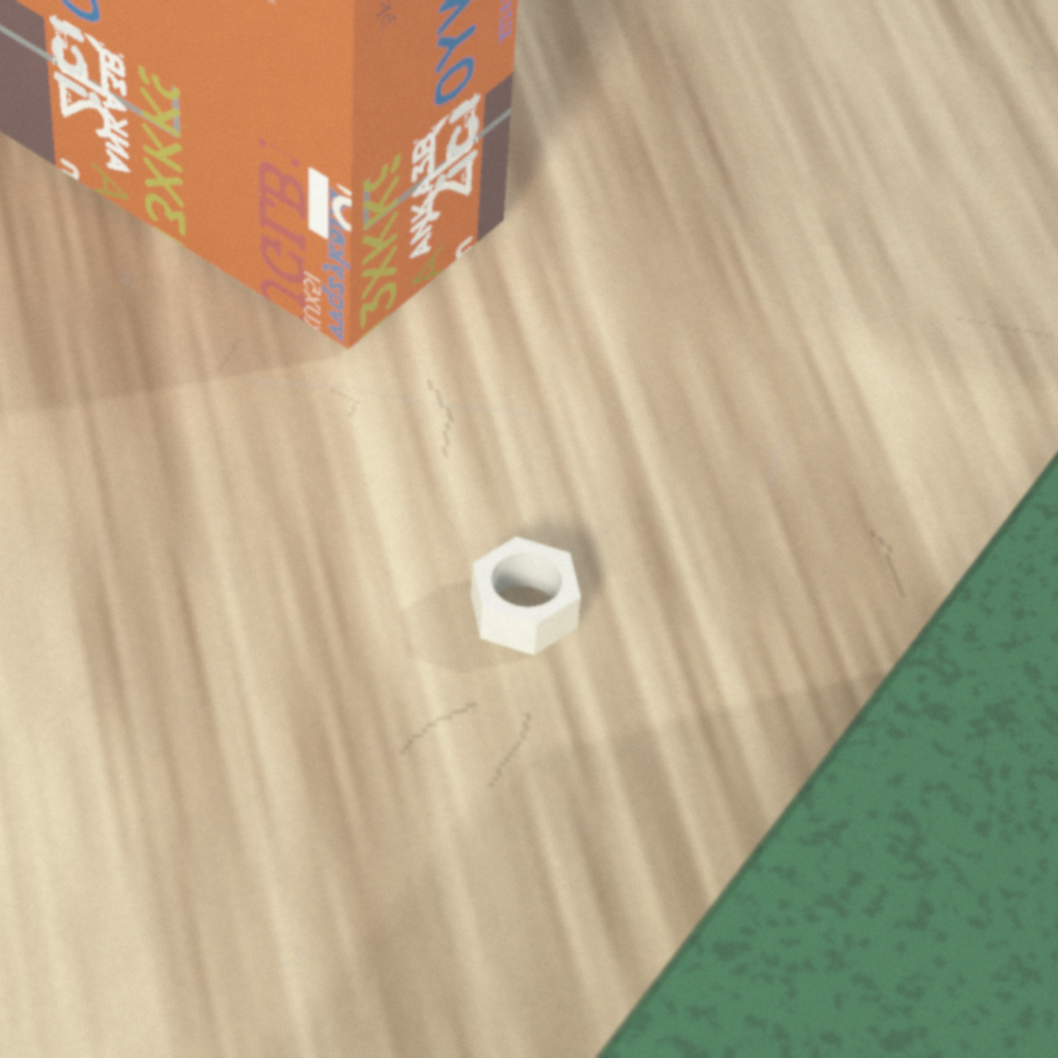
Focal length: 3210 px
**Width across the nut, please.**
1 cm

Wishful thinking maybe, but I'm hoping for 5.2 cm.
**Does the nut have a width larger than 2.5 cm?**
no

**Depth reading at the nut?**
31.6 cm

